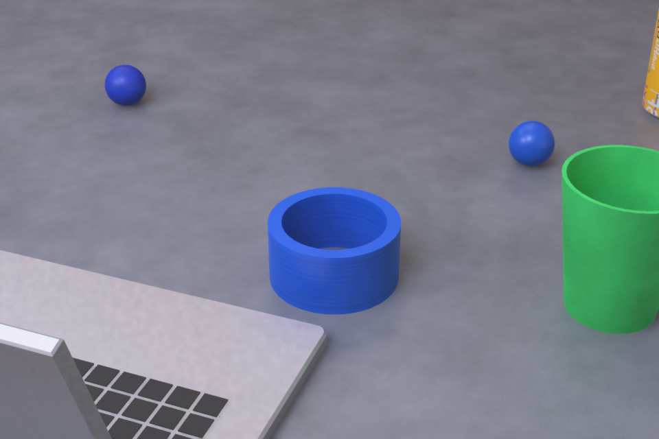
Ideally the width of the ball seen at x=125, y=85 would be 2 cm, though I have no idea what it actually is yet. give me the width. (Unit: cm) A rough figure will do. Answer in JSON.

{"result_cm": 4}

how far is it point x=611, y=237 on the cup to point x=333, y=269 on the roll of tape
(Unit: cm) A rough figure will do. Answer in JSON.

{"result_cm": 18}

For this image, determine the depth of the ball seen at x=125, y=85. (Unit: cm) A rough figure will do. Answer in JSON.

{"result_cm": 98}

